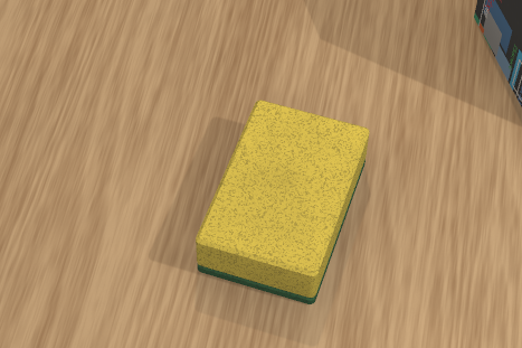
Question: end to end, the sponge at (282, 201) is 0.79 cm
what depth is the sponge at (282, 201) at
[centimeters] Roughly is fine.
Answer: 63 cm

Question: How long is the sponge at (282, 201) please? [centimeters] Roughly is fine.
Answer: 0.79 cm can't be right. It looks like about 11 cm.

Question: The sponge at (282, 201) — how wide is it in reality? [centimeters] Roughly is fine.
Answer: 7 cm

